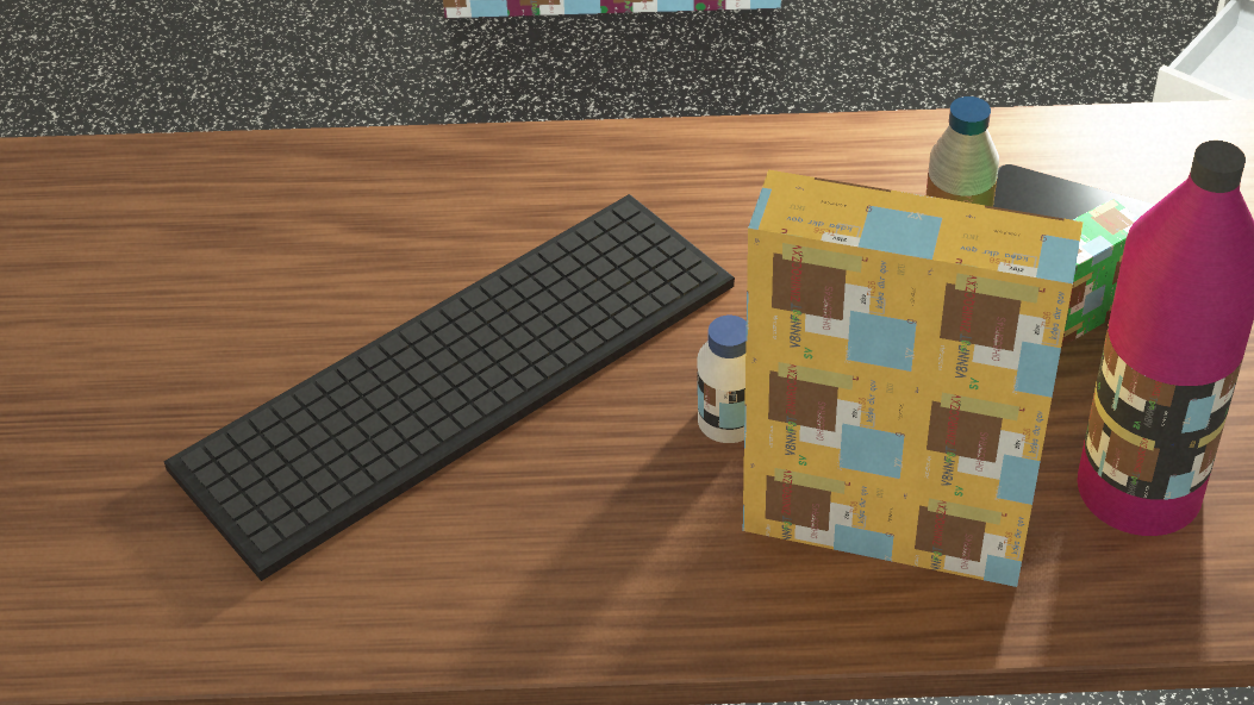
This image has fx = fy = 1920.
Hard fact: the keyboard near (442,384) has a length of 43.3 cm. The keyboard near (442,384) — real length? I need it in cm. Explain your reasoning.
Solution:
Real size = 43.3 cm (given)
No estimate is needed, so the answer is 43.3 cm.
